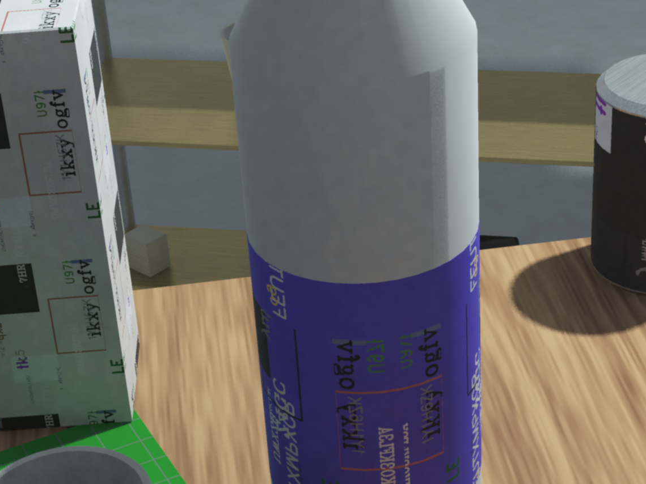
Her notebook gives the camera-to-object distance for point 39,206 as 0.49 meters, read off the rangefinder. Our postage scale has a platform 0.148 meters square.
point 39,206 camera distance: 0.49 meters
